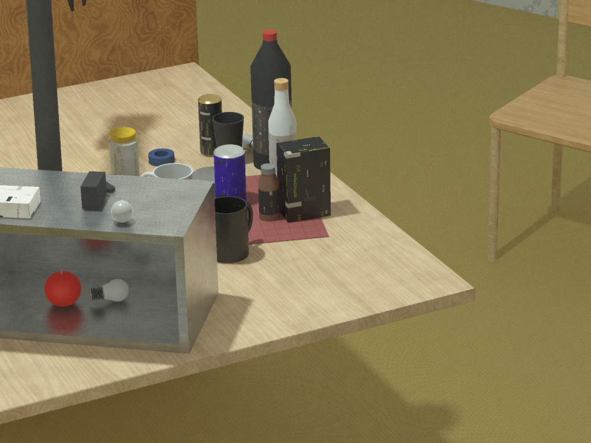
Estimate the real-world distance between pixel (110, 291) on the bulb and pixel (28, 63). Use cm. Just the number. 116
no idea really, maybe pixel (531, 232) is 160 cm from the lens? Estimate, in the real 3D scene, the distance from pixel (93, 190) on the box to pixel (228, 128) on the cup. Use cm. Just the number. 75
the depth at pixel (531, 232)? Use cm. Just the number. 582
